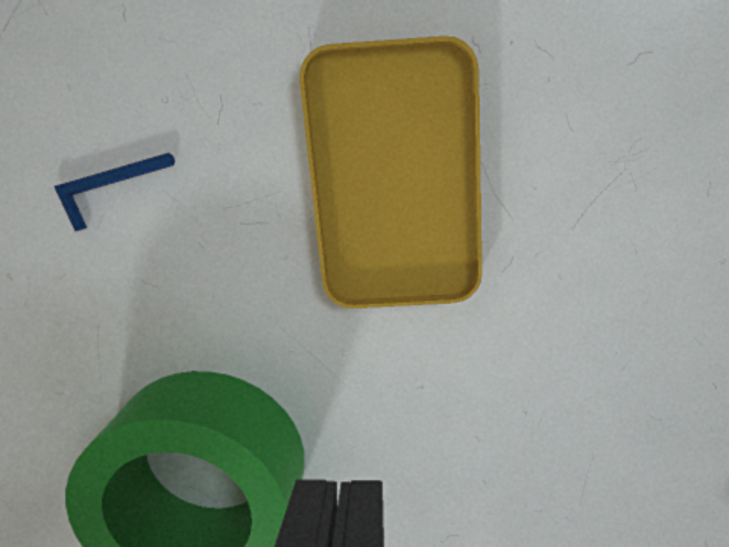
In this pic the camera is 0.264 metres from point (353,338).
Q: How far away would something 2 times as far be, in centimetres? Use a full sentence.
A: That would be 52.8cm.
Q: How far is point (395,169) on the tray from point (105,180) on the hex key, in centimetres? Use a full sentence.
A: The segment joining point (395,169) on the tray and point (105,180) on the hex key has a length of 12.9cm.
